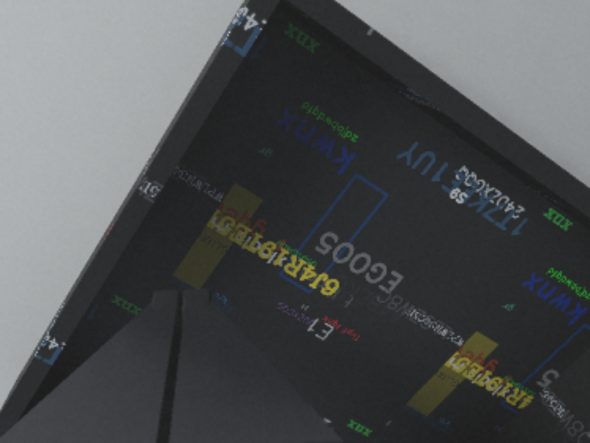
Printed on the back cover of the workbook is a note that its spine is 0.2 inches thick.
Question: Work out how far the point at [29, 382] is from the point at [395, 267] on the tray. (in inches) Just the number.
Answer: 5.1

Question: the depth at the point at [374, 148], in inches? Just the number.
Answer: 6.8

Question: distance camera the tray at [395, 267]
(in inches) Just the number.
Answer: 7.4

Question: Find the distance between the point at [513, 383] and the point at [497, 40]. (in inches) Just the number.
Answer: 5.1

